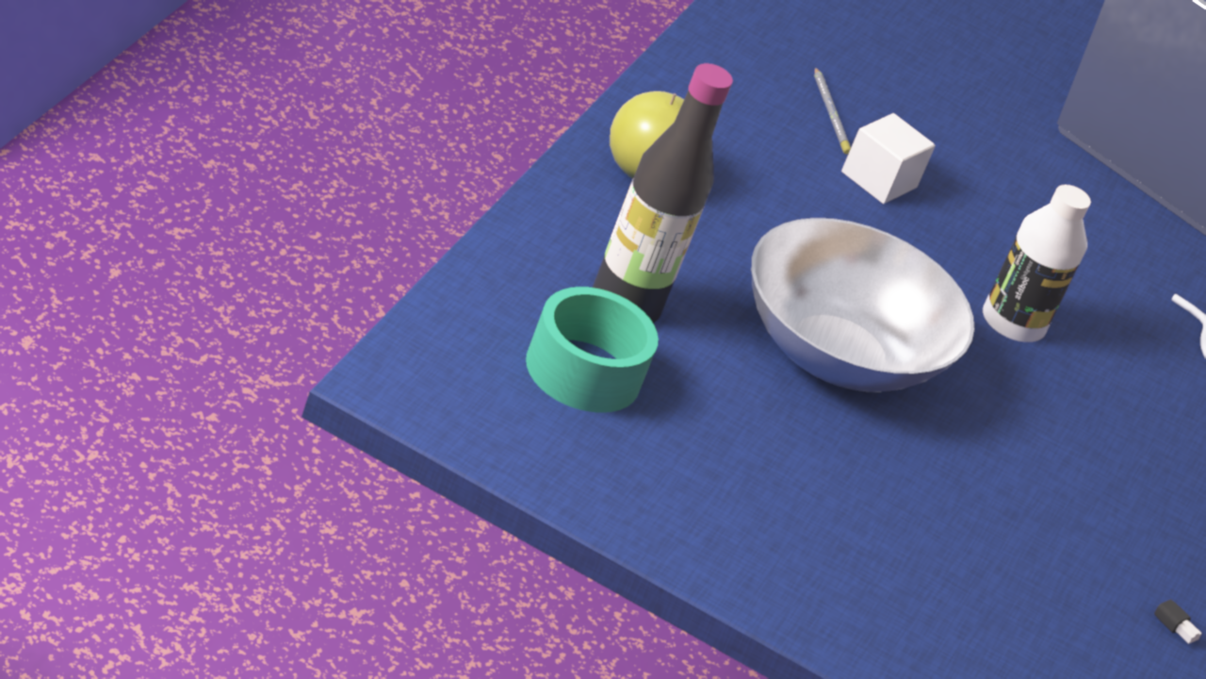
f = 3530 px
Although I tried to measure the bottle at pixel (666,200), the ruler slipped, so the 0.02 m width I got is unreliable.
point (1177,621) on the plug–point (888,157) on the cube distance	0.53 m
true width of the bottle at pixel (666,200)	0.06 m
